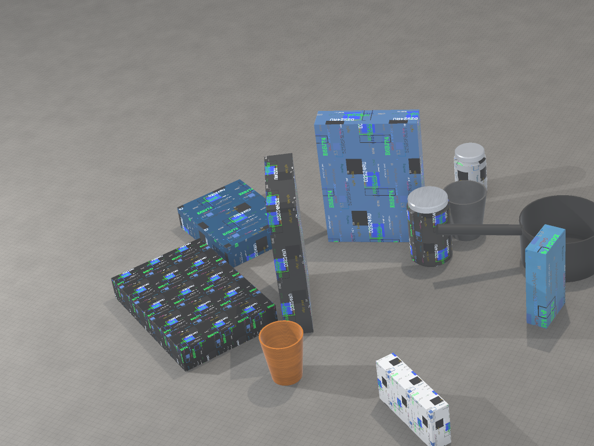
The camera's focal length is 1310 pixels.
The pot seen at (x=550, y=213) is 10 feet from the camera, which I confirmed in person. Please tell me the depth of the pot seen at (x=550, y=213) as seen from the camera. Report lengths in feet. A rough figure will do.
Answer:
10 feet
